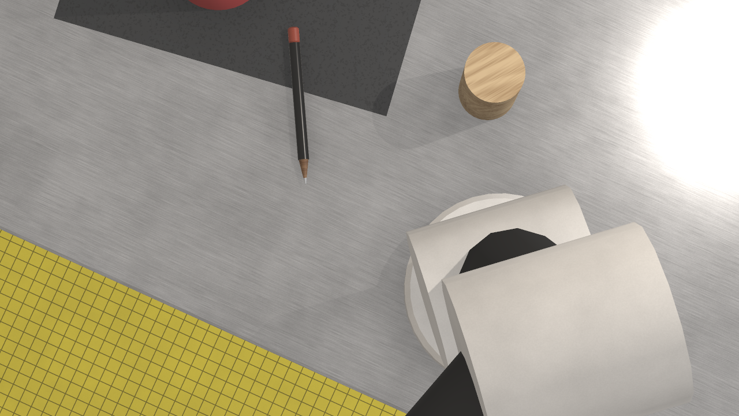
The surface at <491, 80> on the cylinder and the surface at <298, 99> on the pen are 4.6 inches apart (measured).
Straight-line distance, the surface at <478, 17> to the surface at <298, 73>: 4.1 inches.
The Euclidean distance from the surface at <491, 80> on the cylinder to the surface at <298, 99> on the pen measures 4.6 inches.
